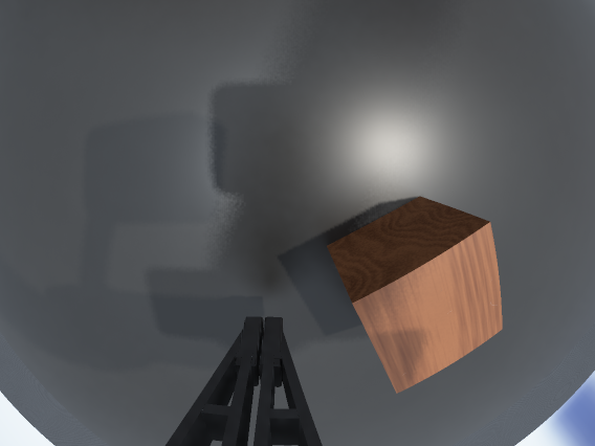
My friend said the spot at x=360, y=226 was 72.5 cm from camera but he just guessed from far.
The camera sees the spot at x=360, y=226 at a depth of 10.9 cm.
